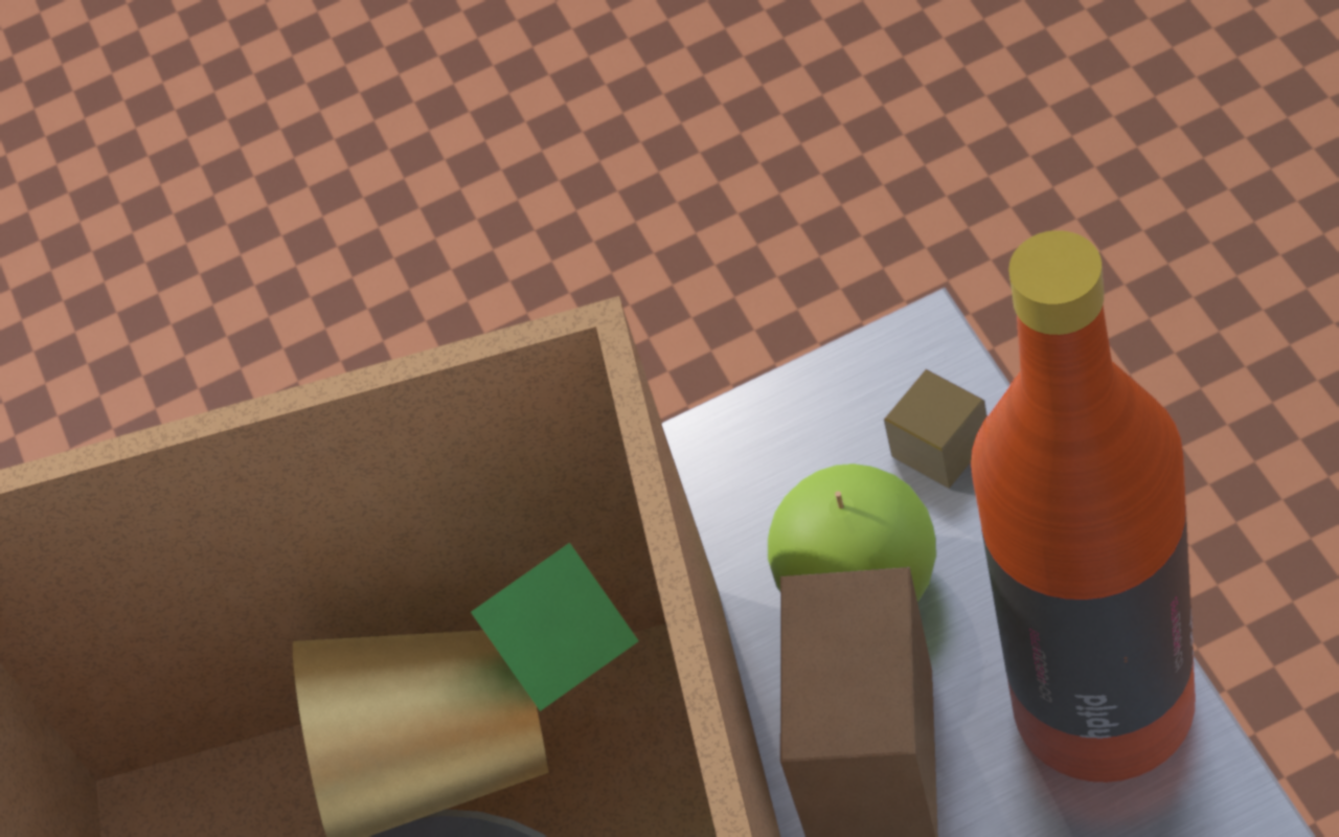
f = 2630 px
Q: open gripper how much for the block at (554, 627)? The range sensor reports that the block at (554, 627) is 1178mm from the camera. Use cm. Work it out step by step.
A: Distance ≈ 117.8 cm (given)
Endpoints: (505, 661), (603, 592)
Apparent size = sqrt((603 - 505)^2 + (661 - 592)^2) = 120 px
True size = distance * apparent size / focal length = 117.8 * 120 / 2630 = 5.4 cm
